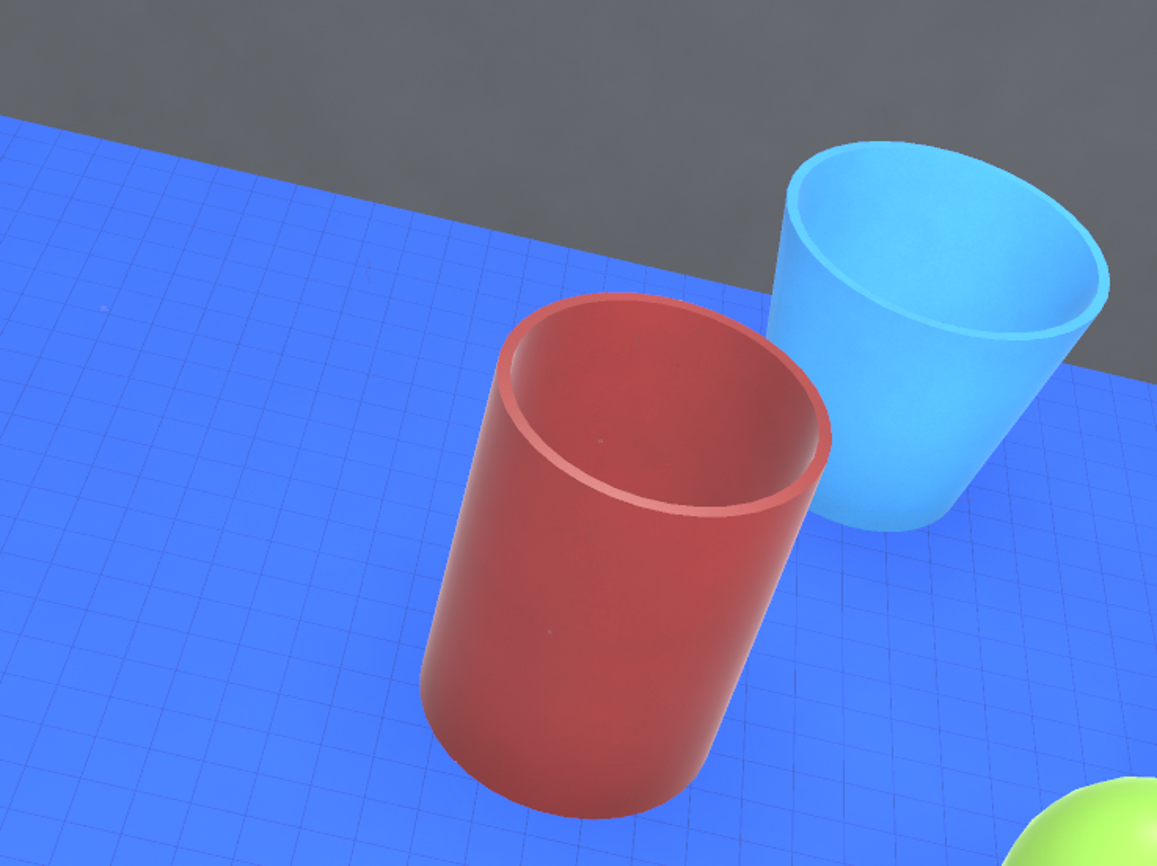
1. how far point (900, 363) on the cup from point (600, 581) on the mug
5.5 inches.
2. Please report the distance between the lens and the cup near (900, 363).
20.8 inches.
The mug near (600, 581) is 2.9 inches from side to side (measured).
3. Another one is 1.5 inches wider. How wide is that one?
4.4 inches.
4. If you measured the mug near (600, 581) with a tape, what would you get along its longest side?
5 inches.
